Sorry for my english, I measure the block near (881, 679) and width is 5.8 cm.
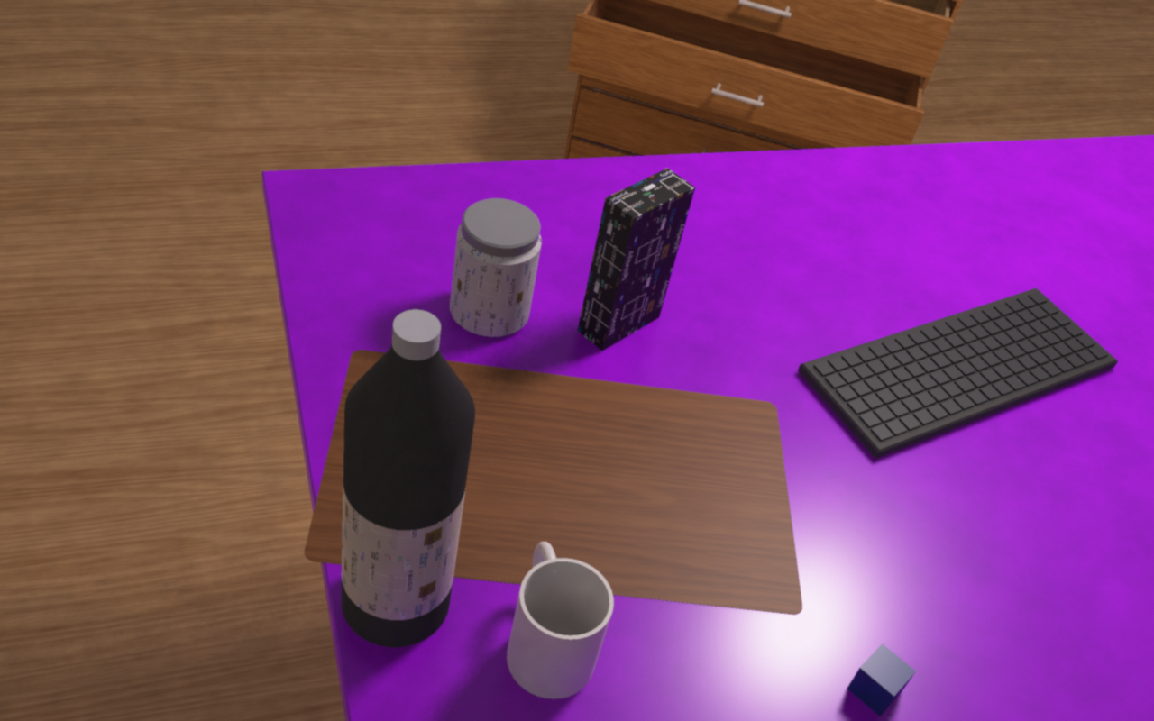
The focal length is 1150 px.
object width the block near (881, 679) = 5.8 cm
